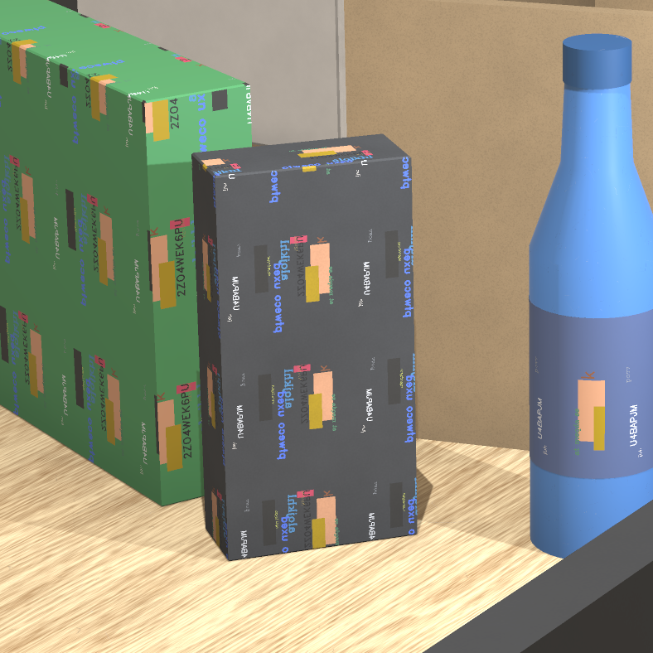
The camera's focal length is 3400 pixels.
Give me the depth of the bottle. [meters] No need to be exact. The camera sees the bottle at a depth of 1.5 metres.
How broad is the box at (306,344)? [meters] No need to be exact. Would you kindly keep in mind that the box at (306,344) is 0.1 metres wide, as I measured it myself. Measured across, the box at (306,344) comes to 0.1 metres.
